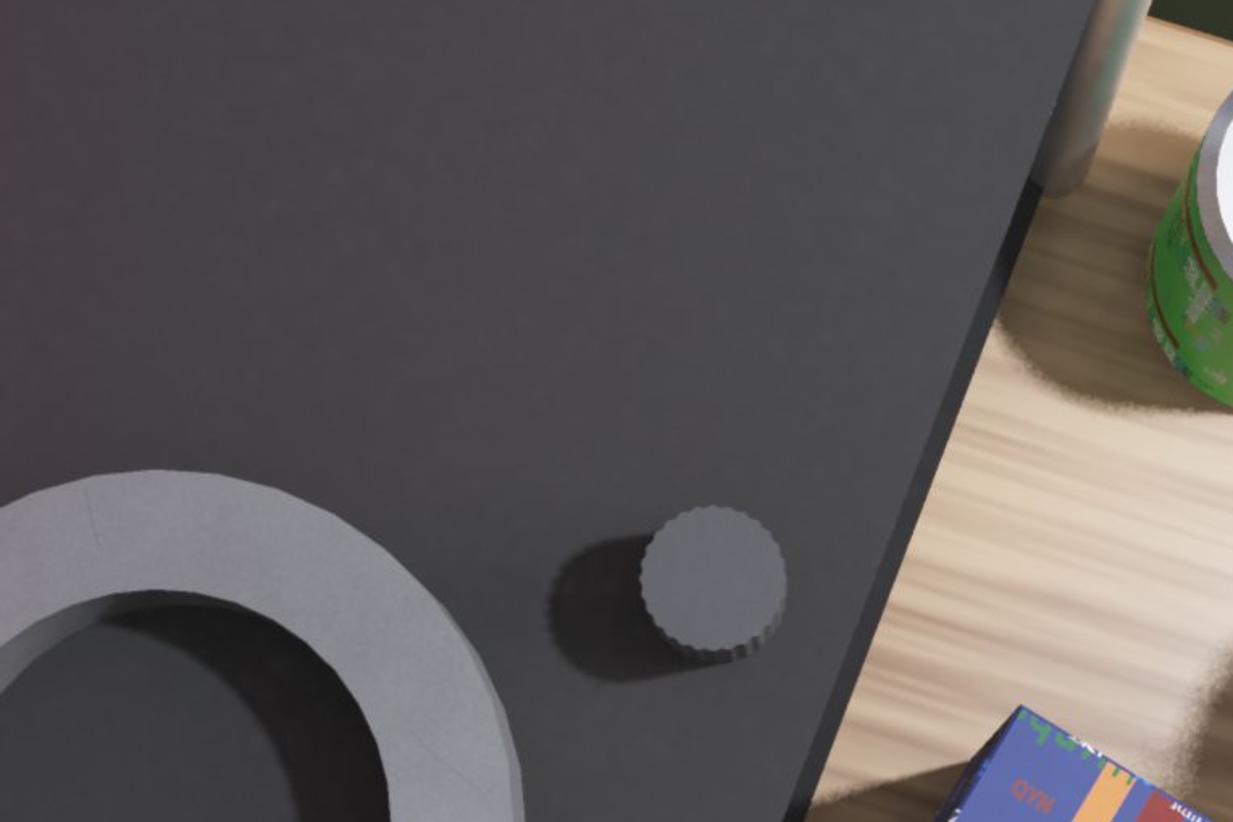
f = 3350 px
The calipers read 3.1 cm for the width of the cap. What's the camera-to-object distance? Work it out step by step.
Actual size ≈ 3.1 cm (given)
Edge pixels: (642, 591), (785, 577)
Size in the image = √((785 − 642)² + (591 − 577)²) = 144 px
Depth = focal length × actual size ÷ size in the image = 3350 × 3.1 ÷ 144 = 72.1 cm
